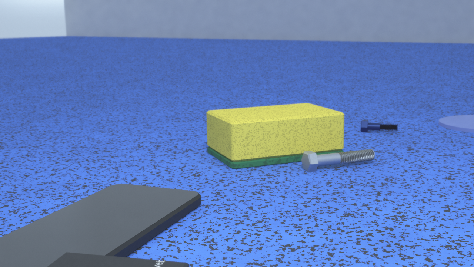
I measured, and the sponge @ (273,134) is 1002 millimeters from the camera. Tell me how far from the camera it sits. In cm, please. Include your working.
Depth = 100.2 cm (as stated)
There's nothing to calculate: the depth is 100.2 cm.
